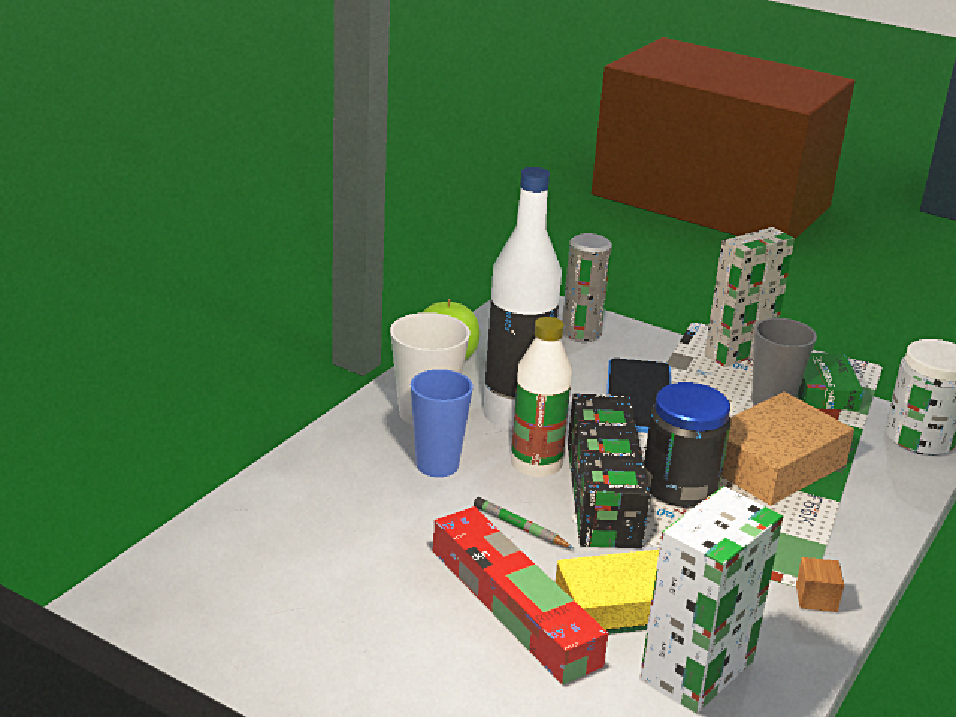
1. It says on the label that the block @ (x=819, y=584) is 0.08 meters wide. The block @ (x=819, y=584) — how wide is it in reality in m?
0.08 meters, as you mentioned.
